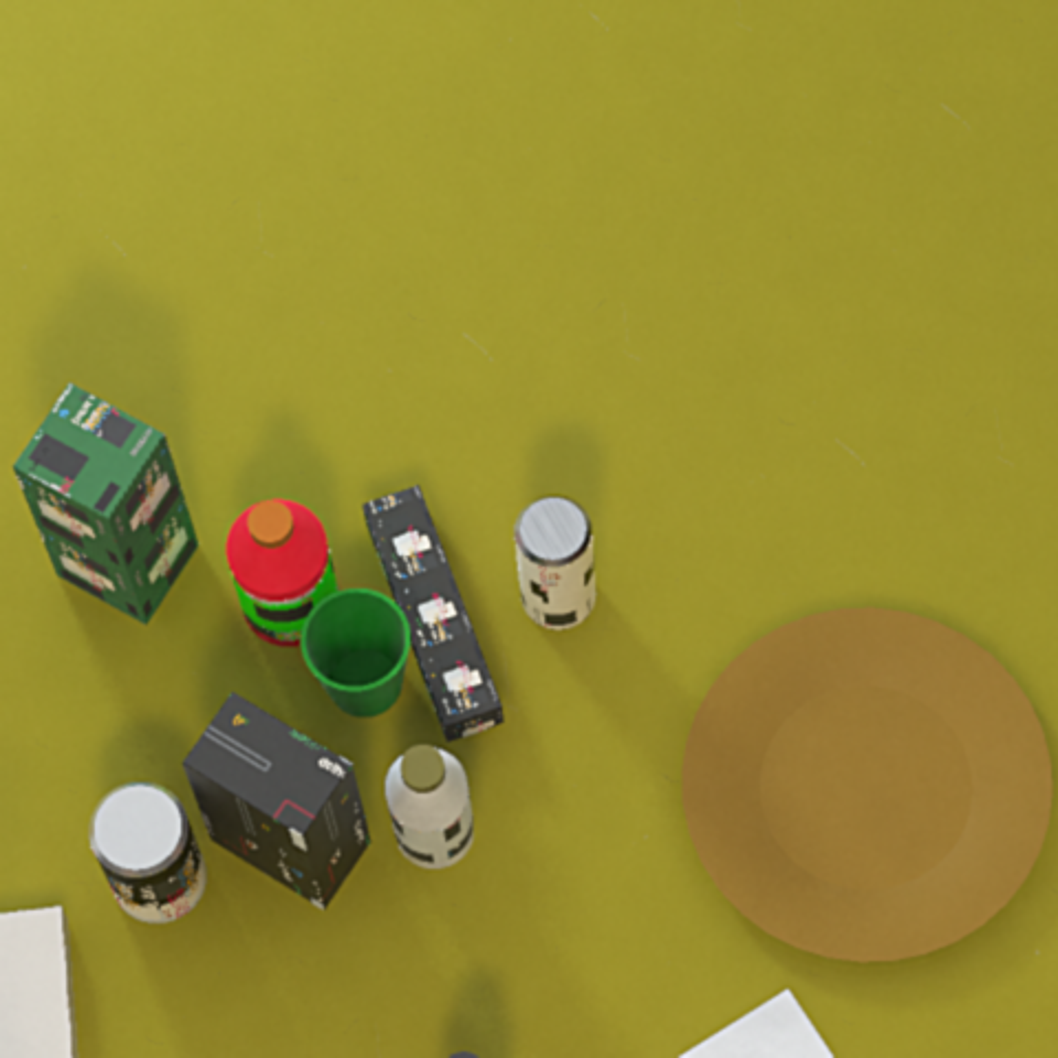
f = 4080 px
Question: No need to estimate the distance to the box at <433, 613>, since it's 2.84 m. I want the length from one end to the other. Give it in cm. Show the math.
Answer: Depth = 284.0 cm (as stated)
Endpoints: (389, 496), (476, 730)
Span in the image = sqrt((476 - 389)^2 + (730 - 496)^2) = 250 px
Real span = depth * span in the image / focal length = 284.0 * 250 / 4080 = 17.4 cm
